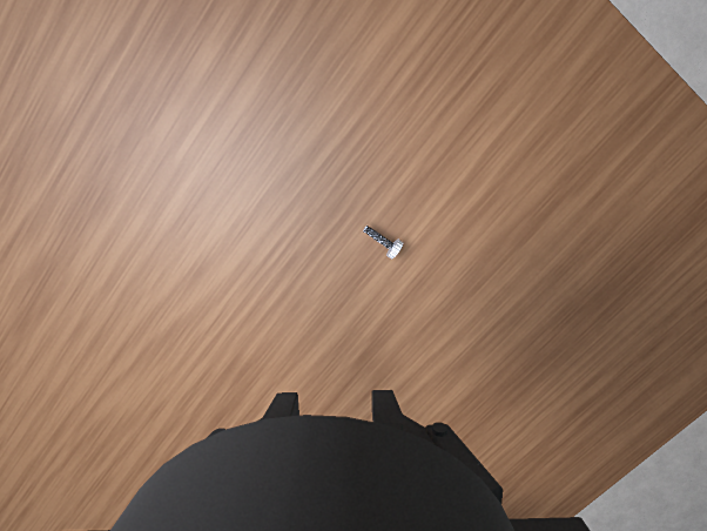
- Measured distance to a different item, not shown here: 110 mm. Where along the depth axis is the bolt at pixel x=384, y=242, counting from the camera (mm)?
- 301 mm.
